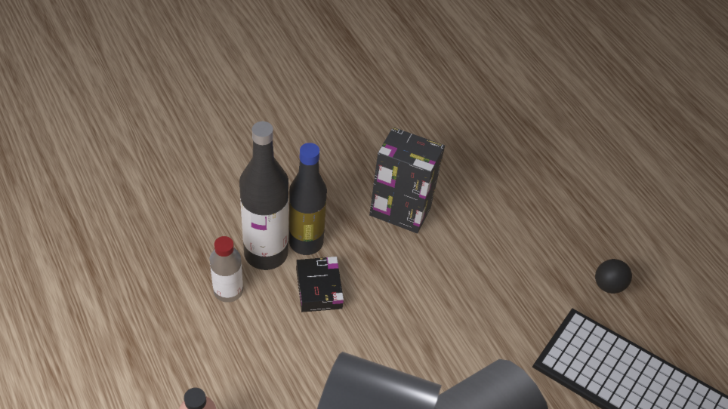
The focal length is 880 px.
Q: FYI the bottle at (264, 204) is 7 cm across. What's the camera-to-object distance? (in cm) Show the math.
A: Actual span = 7.0 cm, as given
Opposite edges: (240, 195), (288, 195)
Apparent span = 288 − 240 = 48 px
Distance from the camera = focal length × actual span ÷ apparent span = 880 × 7.0 ÷ 48 = 128.3 cm
